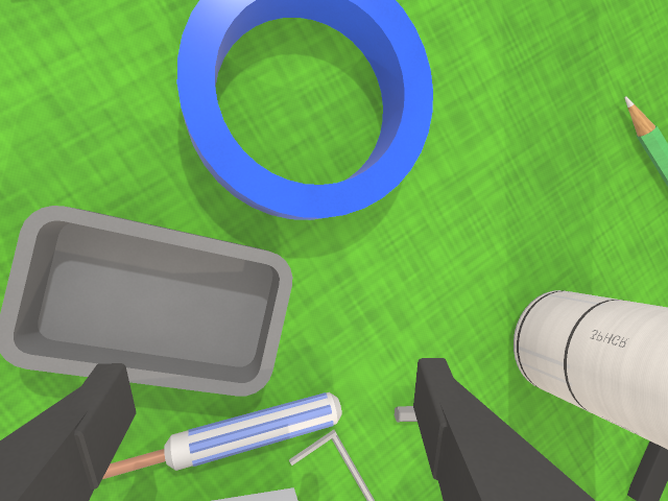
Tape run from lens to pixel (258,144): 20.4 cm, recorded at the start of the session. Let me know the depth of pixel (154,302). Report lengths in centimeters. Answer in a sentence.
It's 19.1 cm away.
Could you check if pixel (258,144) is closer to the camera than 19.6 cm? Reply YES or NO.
NO
